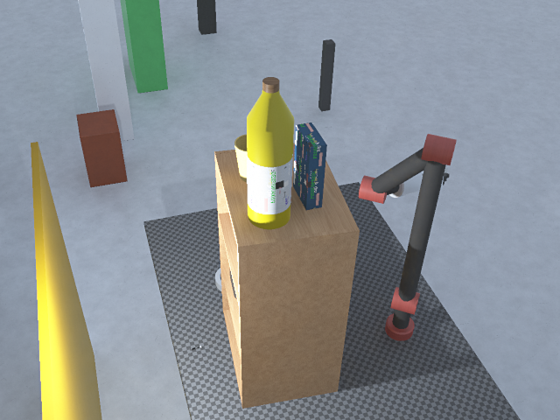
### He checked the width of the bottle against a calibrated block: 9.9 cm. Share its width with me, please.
9.9 cm

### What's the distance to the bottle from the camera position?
Approximately 137 cm

